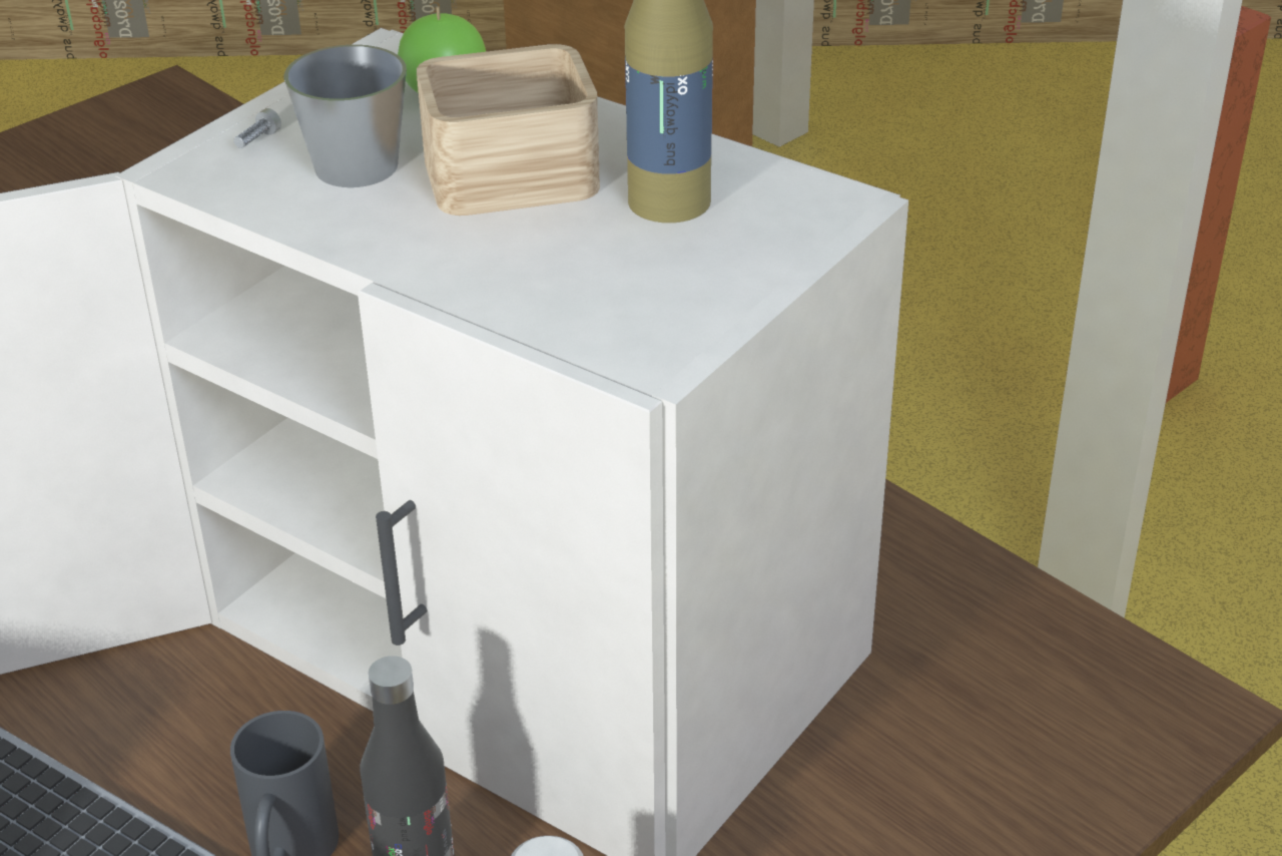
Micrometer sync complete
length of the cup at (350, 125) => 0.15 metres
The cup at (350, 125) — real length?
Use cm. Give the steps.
Physical span ≈ 15.0 cm (from the question)
Answer: 15.0 cm
